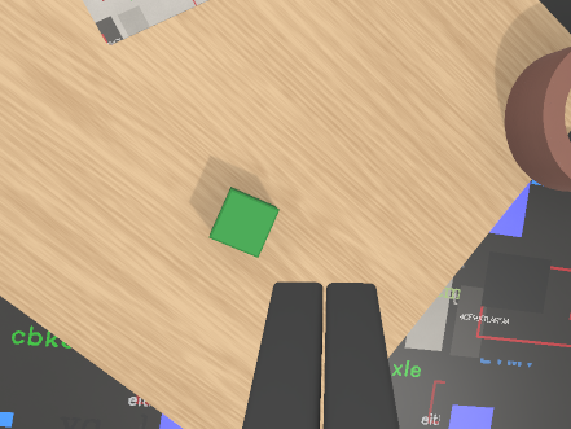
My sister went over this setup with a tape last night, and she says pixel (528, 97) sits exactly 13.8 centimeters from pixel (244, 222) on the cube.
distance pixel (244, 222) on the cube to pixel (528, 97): 13.8 centimeters
